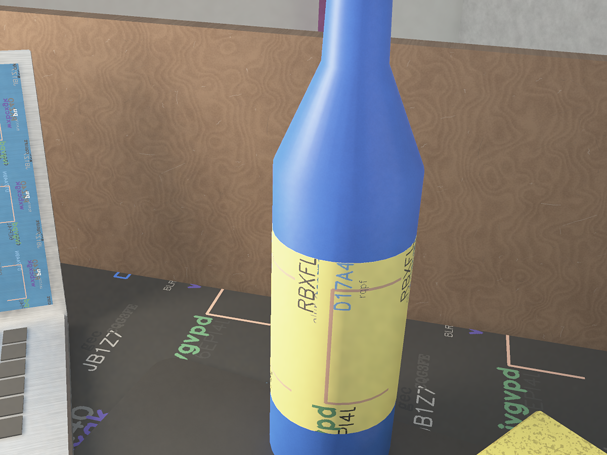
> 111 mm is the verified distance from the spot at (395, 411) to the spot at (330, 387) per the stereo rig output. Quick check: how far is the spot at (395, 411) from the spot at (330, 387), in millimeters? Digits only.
111
